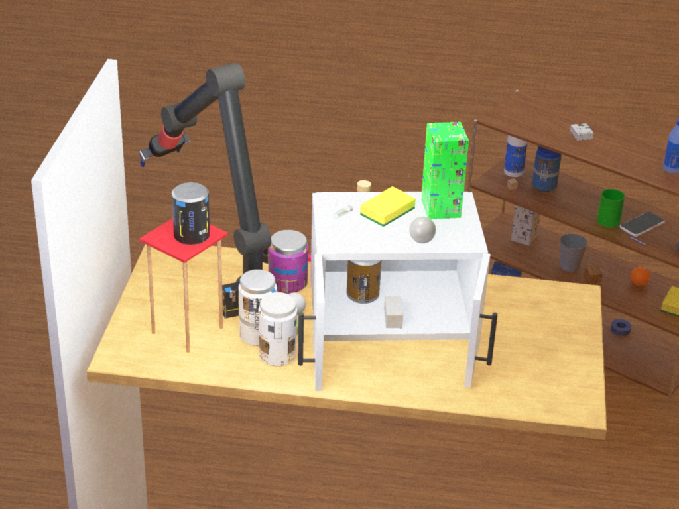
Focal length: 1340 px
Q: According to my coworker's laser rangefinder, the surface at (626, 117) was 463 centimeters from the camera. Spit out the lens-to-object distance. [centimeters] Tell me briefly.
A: In camera coordinates, the surface at (626, 117) has a depth of 463 centimeters.
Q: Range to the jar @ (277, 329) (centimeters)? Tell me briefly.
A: The distance from the camera to the jar @ (277, 329) is 222 centimeters.
